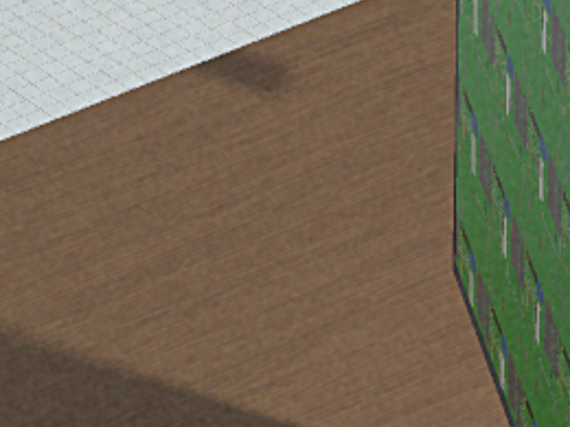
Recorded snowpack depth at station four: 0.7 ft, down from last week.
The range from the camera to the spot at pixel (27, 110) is 17.1 ft.
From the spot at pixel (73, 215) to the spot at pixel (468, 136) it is 1.4 ft.
